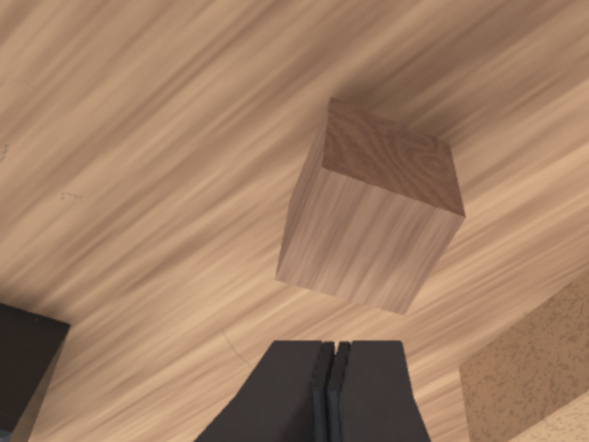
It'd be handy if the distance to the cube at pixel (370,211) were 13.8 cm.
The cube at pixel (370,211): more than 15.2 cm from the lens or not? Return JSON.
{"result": false}

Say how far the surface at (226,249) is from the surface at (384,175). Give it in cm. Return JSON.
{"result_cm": 6.8}

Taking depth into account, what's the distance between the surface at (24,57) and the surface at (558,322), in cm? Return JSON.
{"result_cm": 15.8}

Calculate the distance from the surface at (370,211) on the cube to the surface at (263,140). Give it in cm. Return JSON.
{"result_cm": 4.3}

